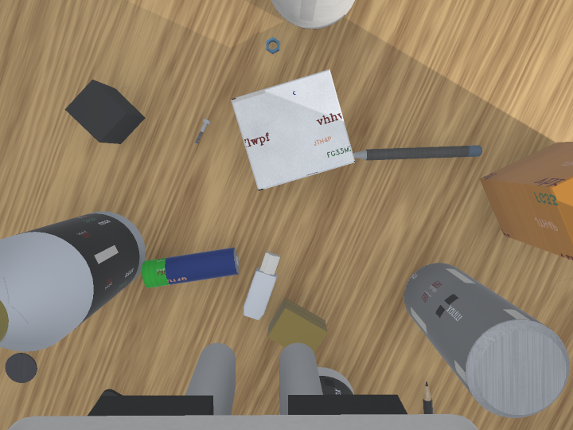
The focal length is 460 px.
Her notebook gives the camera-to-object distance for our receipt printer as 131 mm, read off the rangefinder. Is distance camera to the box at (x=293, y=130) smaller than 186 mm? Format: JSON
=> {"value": false}
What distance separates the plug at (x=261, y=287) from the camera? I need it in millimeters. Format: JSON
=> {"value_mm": 352}
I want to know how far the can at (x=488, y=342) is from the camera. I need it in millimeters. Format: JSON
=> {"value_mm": 232}
